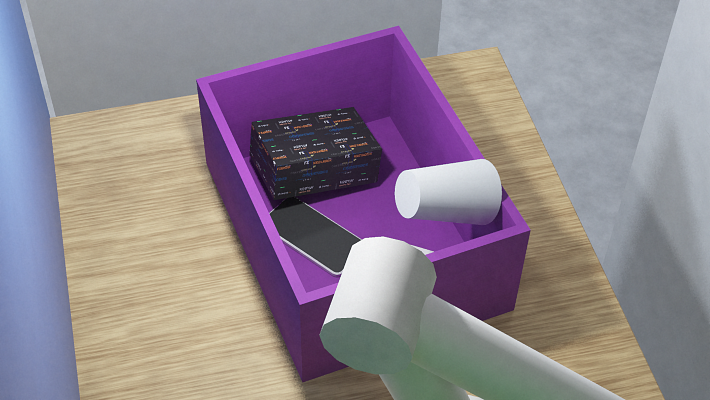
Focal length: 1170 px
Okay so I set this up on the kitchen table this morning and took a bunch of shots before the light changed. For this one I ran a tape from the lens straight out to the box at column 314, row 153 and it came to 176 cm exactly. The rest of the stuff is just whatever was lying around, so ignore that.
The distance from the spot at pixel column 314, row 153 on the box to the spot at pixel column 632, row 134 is 177 cm.
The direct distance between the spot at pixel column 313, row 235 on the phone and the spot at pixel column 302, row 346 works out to 26 cm.
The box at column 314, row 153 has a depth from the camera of 176 cm.
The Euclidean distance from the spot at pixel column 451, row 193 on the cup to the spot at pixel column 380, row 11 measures 92 cm.
